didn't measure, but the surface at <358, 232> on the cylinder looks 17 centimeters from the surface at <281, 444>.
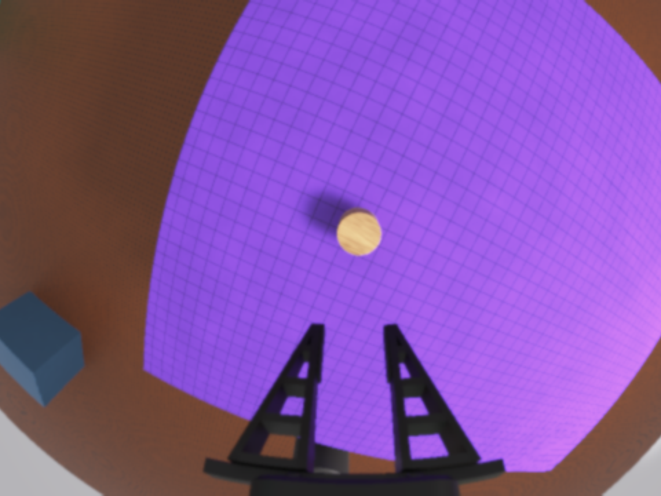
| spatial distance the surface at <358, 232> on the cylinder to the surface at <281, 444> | 169 centimeters |
